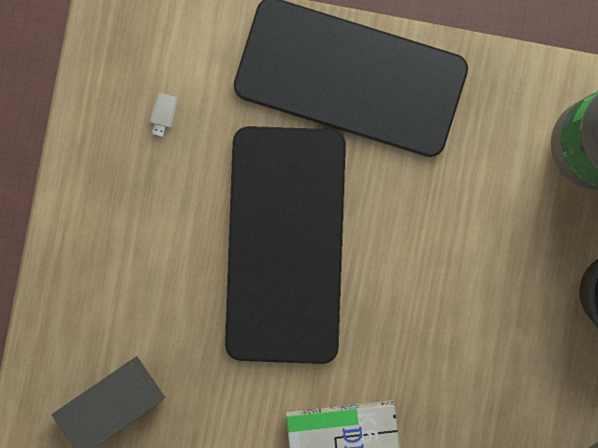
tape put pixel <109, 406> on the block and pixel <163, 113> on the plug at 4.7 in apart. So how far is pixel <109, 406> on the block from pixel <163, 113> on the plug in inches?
4.7 in
